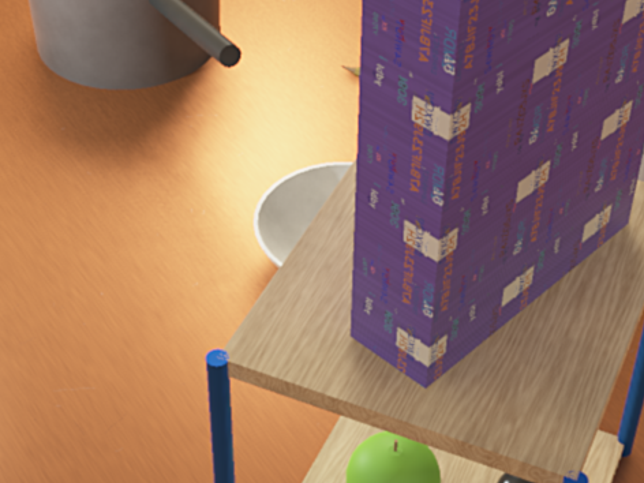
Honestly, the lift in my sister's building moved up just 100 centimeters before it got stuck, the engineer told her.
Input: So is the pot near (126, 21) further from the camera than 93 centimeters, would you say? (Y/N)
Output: Y.
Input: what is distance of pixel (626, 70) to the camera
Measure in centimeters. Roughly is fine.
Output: About 73 centimeters.
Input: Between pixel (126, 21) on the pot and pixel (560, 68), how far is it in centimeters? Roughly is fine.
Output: About 73 centimeters.
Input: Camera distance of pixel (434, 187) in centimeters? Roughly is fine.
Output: About 64 centimeters.
